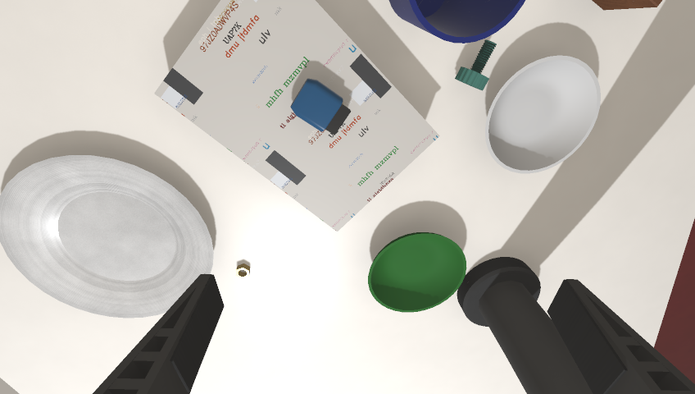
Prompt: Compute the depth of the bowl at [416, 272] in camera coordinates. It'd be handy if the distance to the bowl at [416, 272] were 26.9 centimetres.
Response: Looks like 36 centimetres.

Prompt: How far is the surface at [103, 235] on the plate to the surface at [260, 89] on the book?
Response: My estimate is 20.9 centimetres.

